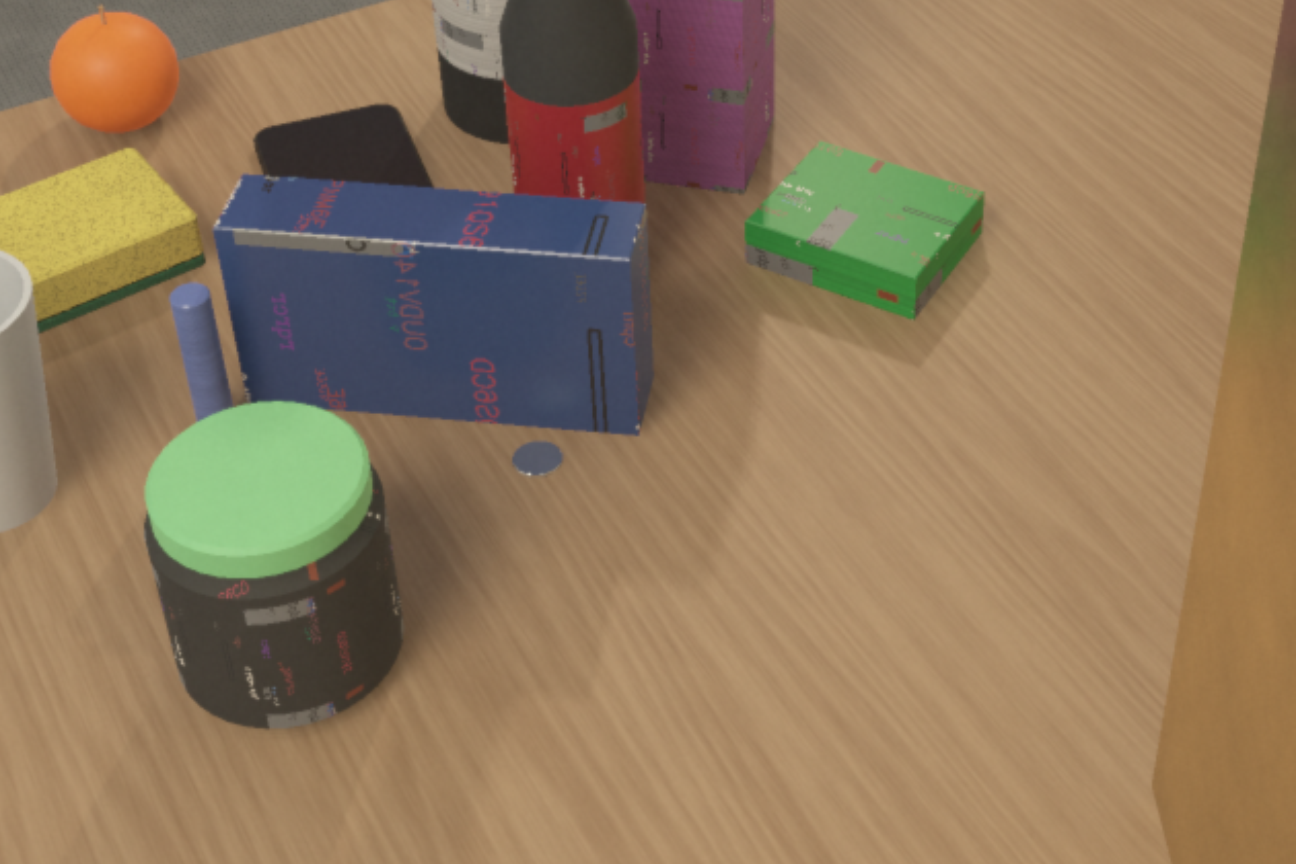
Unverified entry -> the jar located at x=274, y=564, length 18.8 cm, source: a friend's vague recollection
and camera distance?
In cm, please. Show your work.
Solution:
Real size ≈ 11.8 cm
Edges: (237, 408), (315, 720)
Apparent size = √((315 - 237)² + (720 - 408)²) = 322 px
Focal length ≈ 2140 px
Distance from the camera = focal length × real size / apparent size = 2140 × 11.8 / 322 = 78.4 cm
